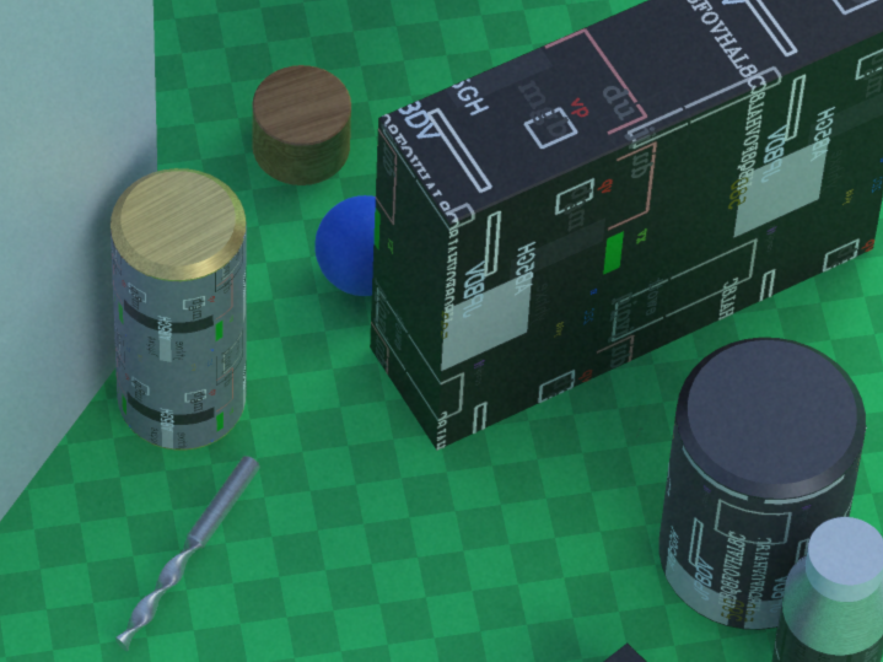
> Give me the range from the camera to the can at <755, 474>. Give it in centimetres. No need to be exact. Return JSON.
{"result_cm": 191}
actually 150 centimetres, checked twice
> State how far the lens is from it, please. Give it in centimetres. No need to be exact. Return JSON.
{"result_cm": 150}
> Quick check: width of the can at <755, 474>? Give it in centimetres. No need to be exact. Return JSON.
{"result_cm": 6}
